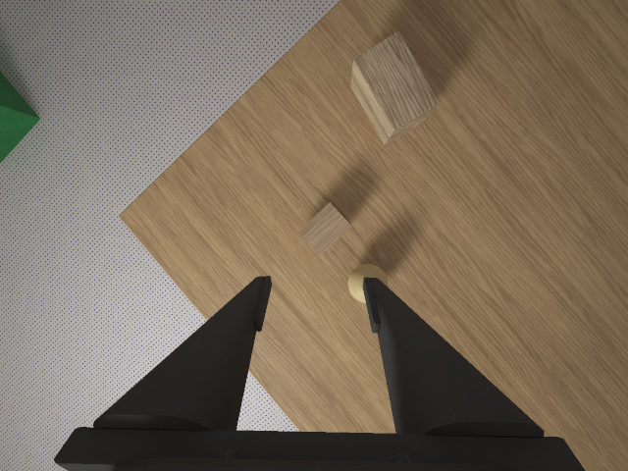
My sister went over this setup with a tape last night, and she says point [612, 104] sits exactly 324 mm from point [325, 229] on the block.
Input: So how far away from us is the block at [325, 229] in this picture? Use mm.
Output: 256 mm.
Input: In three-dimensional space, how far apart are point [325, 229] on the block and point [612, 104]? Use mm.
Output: 324 mm.
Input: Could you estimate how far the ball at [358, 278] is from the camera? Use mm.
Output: 254 mm.
